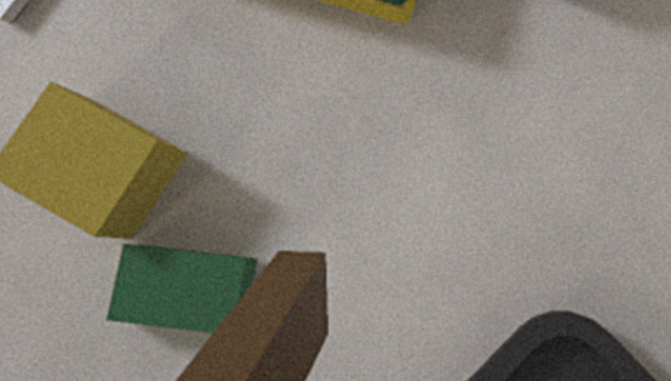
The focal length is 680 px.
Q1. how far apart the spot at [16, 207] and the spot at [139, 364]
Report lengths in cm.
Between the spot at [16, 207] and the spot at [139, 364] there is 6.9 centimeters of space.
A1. 6.9 centimeters

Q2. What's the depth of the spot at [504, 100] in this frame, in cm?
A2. approximately 23.6 centimeters

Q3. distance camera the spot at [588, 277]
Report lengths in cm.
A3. approximately 22.5 centimeters

